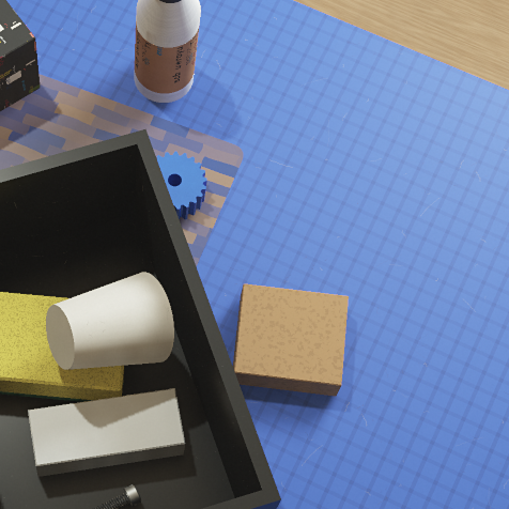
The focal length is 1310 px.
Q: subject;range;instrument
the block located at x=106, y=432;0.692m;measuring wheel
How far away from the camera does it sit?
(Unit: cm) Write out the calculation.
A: Depth = 69.2 cm (as stated)
There's nothing to calculate: the depth is 69.2 cm.
